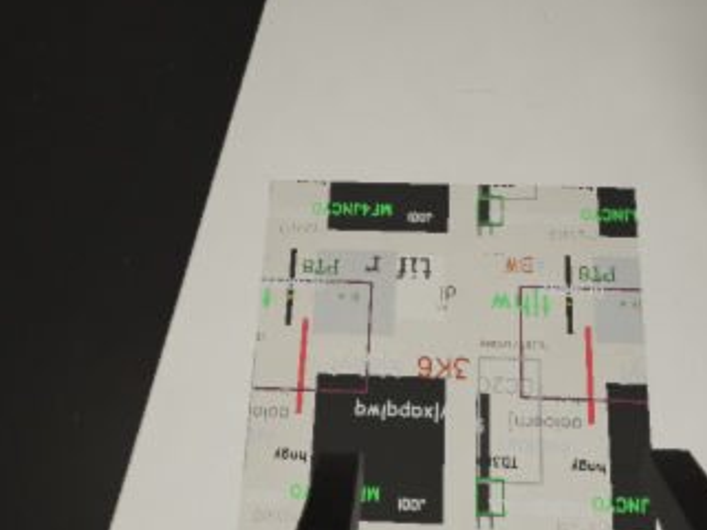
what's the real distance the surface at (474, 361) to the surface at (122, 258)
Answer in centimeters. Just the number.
100.8

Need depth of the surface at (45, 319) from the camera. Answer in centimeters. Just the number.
119.6

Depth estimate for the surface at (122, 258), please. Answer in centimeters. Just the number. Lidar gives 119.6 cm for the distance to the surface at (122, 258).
119.6

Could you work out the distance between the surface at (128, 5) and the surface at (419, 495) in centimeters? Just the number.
130.7

